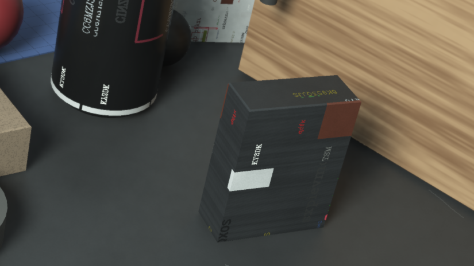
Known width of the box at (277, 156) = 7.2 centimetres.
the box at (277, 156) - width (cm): 7.2
